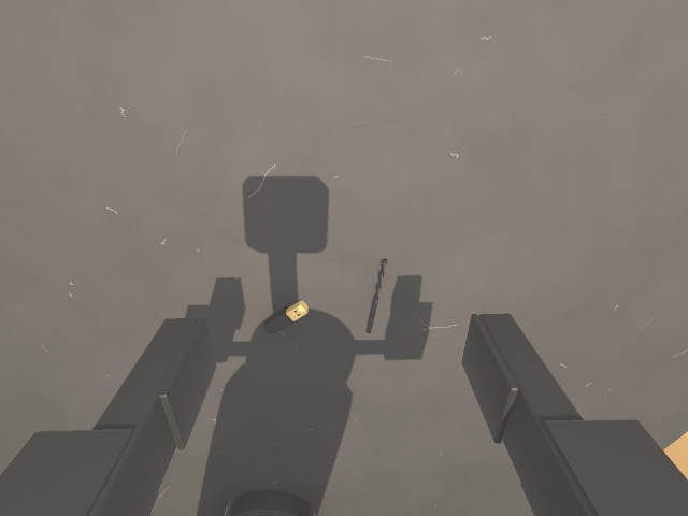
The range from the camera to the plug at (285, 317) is 9.2 inches.
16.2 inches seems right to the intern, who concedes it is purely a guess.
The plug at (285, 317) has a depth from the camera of 9.2 inches.
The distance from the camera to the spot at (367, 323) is 9.9 inches.
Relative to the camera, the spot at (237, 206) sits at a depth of 8.2 inches.
